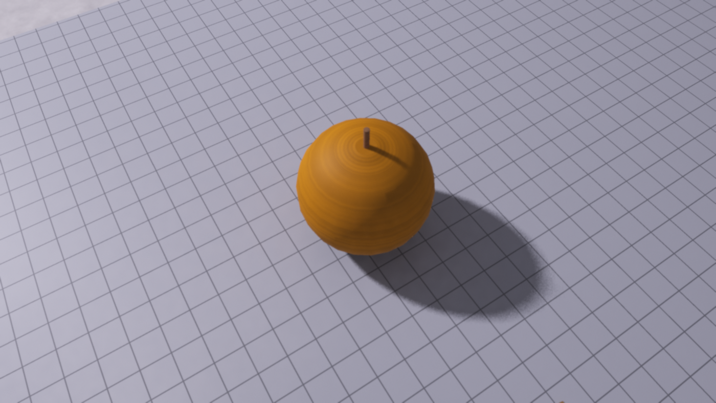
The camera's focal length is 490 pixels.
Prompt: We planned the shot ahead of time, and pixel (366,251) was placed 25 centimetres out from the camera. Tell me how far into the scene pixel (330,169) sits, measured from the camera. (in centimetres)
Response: About 23.6 centimetres

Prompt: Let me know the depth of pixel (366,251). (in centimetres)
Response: 25 centimetres

